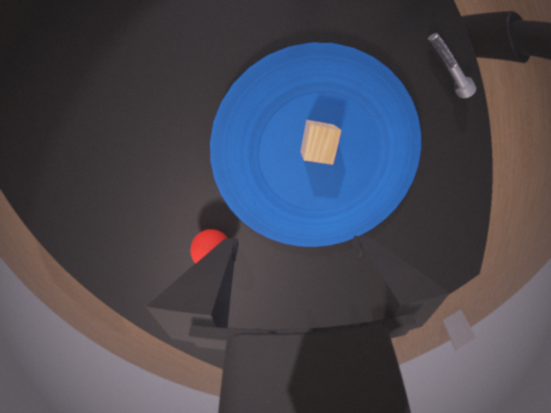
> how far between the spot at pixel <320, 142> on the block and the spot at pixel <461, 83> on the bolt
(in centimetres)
20.7 cm.
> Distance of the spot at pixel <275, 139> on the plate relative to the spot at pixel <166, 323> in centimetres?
20.3 cm.
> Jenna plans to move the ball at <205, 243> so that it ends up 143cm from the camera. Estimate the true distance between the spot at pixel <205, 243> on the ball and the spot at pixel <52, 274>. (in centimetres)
262.8 cm.
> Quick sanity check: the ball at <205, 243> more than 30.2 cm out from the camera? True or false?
False.
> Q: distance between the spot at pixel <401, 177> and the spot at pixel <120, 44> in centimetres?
38.4 cm.
